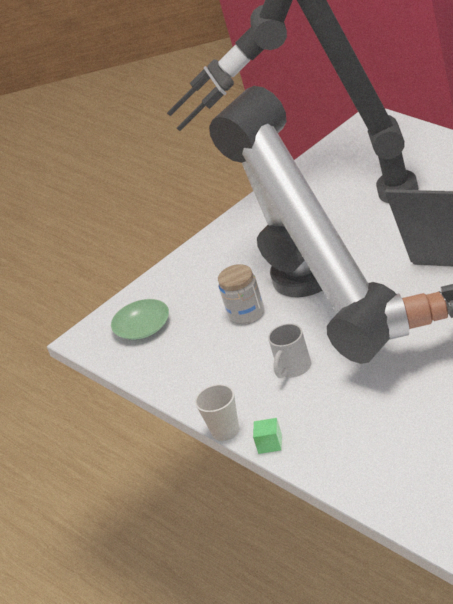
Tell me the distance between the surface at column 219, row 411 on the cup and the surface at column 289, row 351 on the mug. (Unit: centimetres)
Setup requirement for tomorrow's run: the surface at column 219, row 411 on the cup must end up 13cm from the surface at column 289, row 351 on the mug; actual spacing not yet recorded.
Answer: 20cm
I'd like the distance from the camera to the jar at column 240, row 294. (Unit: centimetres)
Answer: 323cm
